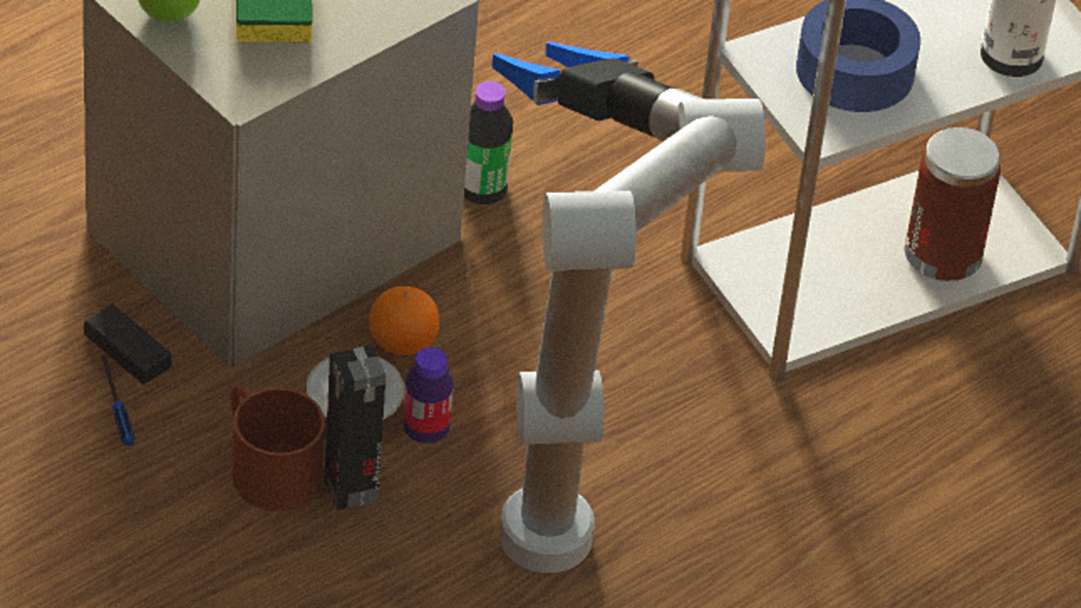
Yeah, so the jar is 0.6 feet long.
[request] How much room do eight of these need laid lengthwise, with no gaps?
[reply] 4.8 feet.
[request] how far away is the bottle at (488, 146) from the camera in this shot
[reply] 15.5 feet.
